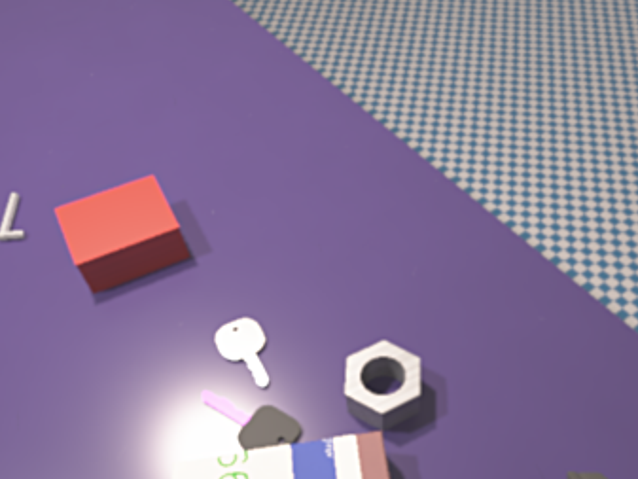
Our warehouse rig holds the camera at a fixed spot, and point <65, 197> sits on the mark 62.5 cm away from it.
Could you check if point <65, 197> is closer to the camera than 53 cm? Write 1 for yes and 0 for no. 0
